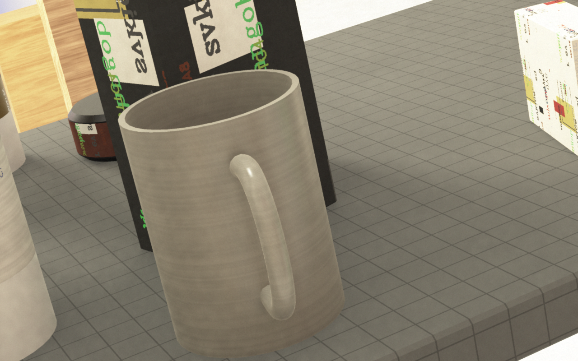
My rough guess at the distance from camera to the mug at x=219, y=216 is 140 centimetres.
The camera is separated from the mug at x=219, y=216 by 50 centimetres.
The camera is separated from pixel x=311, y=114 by 65 centimetres.
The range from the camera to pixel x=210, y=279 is 51 centimetres.
